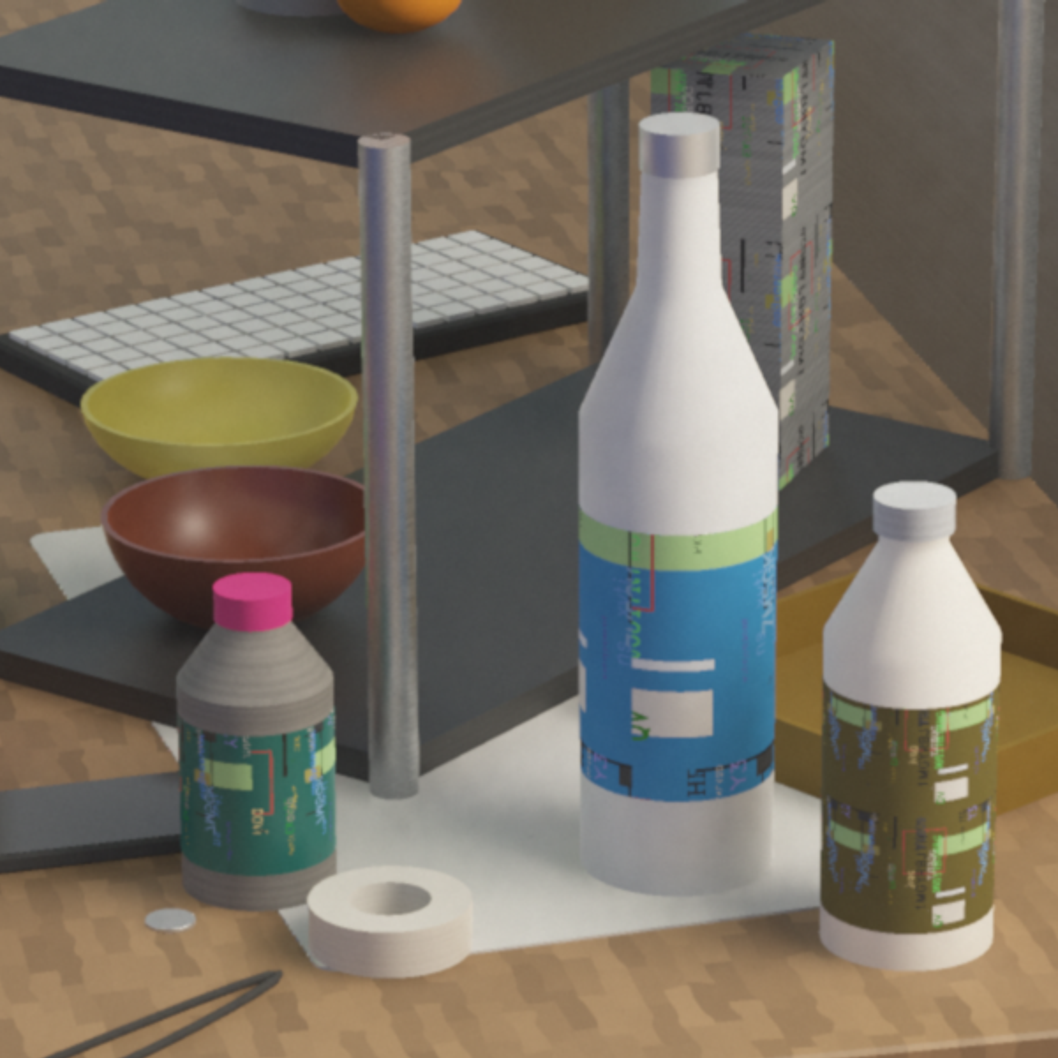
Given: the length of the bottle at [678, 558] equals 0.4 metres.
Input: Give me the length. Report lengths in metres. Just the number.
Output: 0.4
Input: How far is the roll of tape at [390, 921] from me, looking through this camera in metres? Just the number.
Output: 2.8
